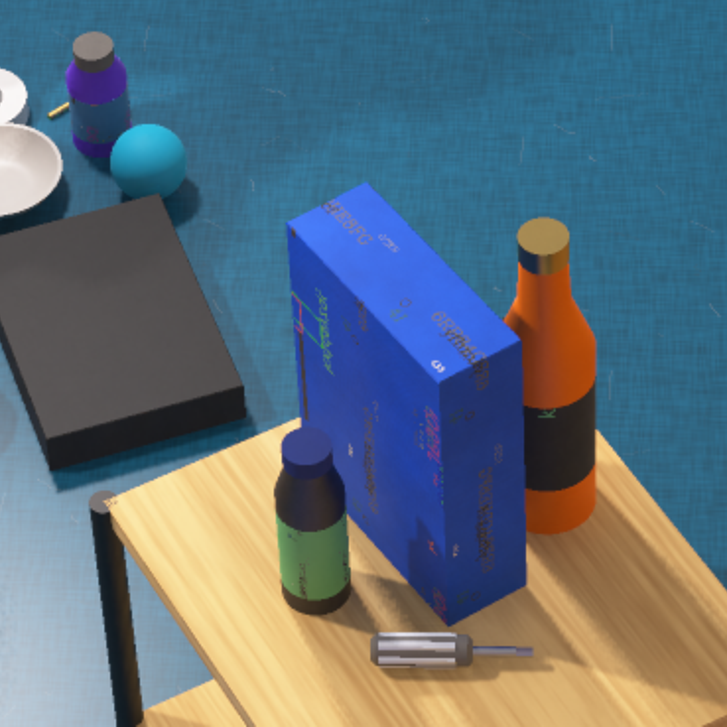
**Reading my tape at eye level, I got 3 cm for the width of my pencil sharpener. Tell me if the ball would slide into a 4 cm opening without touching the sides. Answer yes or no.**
No.

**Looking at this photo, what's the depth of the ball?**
325 cm.

